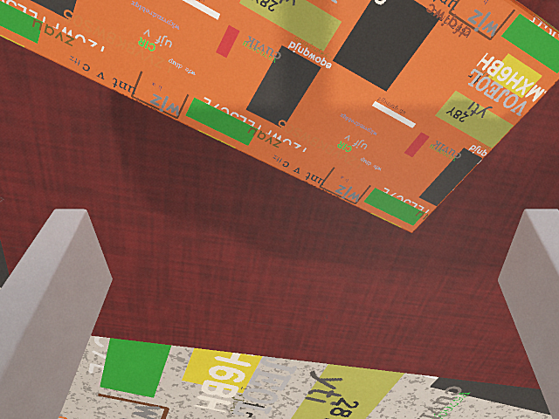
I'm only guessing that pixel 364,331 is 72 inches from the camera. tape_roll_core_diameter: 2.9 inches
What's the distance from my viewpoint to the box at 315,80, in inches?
6.2 inches
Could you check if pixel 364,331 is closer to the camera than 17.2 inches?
yes
